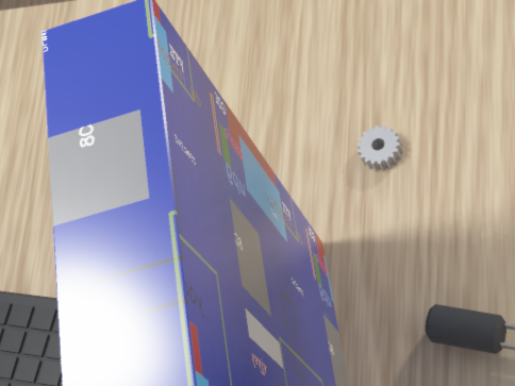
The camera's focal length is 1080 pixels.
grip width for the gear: 3 cm
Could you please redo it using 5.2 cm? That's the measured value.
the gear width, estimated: 5.2 cm
